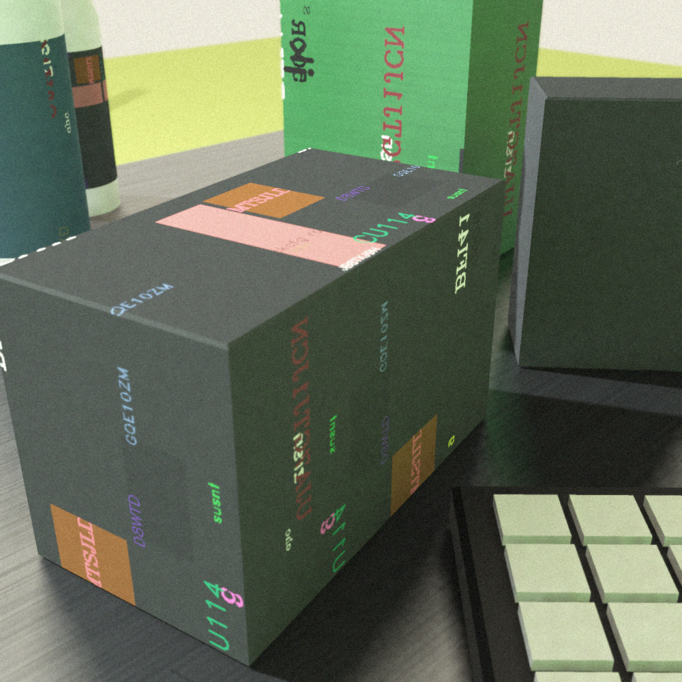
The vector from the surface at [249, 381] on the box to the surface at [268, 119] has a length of 362 cm.
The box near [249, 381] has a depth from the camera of 17 cm.
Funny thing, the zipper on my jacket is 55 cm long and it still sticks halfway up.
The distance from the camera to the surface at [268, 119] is 365 cm.
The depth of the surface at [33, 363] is 19 cm.
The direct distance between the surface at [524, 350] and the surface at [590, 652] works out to 15 cm.
